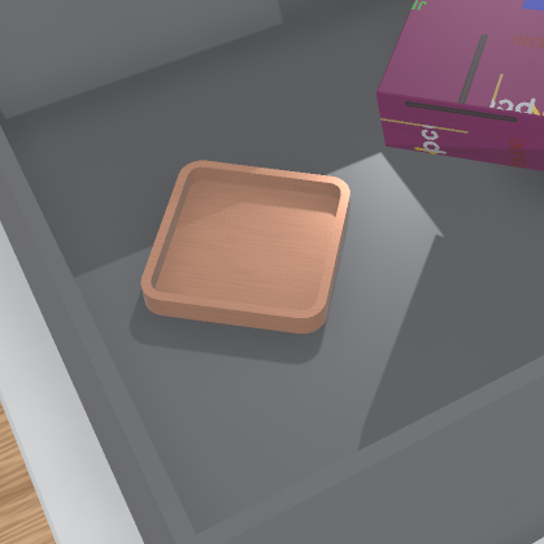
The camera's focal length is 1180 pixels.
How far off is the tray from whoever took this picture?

It's roughly 68.1 cm from the lens.

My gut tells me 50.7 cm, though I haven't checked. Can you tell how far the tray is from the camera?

The depth is 68.1 cm.

